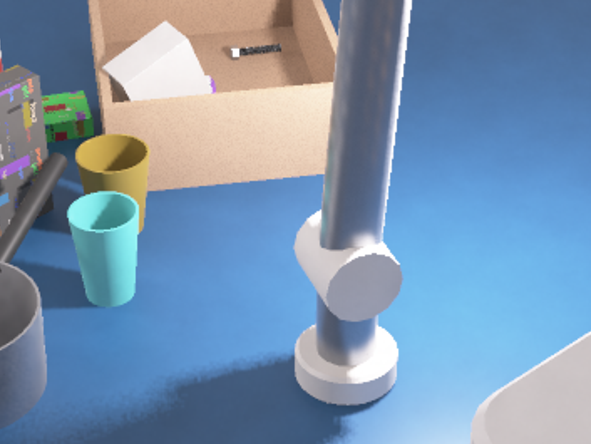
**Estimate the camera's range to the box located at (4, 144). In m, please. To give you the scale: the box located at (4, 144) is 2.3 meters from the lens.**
2.3 meters

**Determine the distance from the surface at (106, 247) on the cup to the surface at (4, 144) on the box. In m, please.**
0.28 meters

